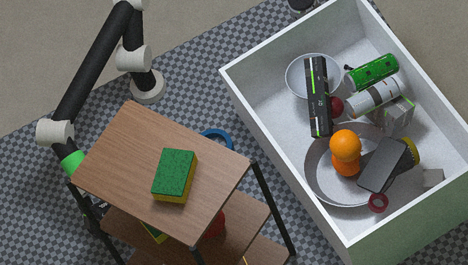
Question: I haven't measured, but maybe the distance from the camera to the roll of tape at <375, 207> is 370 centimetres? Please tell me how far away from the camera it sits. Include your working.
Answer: Real size: about 5.0 cm
Opposite edges: (367, 202), (388, 202)
Apparent size = 388 - 367 = 21 px
Focal length: about 1730 px
Distance from the camera = focal length * real size / apparent size = 1730 * 5.0 / 21 = 411.9 cm
